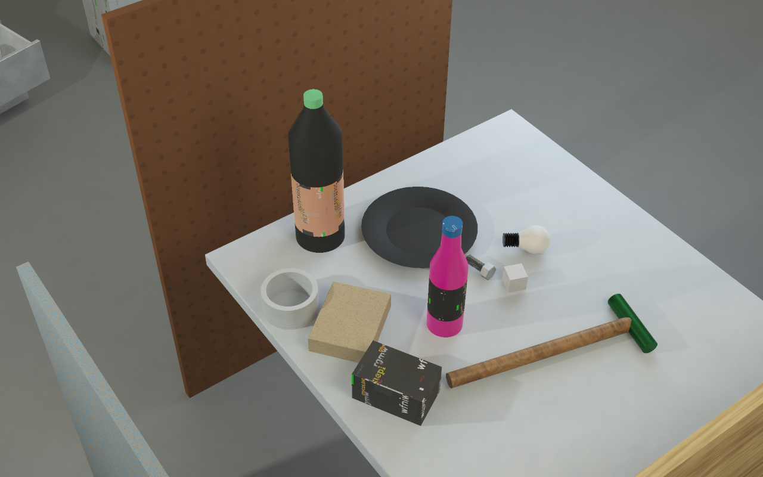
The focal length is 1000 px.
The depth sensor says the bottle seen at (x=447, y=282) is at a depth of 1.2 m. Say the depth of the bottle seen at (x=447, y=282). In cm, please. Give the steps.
Depth: about 120.0 cm (given)
So the depth is 120.0 cm.
